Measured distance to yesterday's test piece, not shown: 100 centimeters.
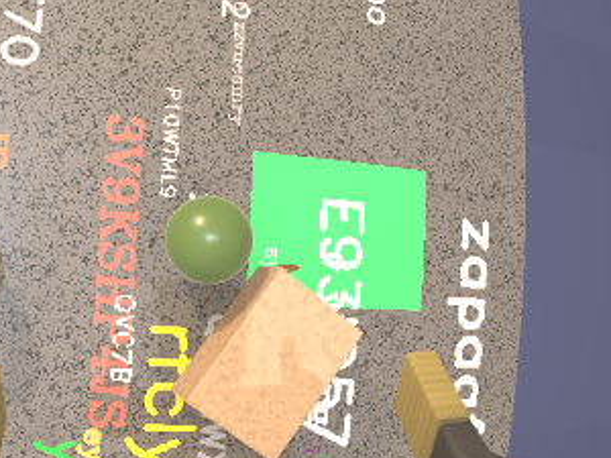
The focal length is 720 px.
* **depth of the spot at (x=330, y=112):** 39.6 centimeters.
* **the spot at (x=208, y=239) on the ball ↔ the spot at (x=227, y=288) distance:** 5.3 centimeters.
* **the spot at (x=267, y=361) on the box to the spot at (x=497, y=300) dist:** 17 centimeters.
